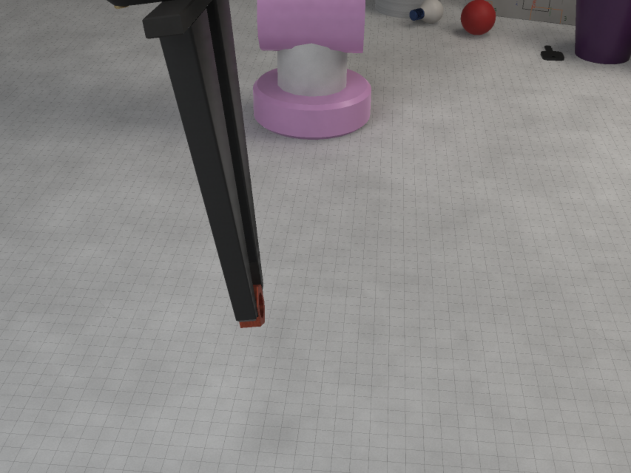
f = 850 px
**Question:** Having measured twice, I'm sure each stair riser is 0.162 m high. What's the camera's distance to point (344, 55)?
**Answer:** 0.793 m

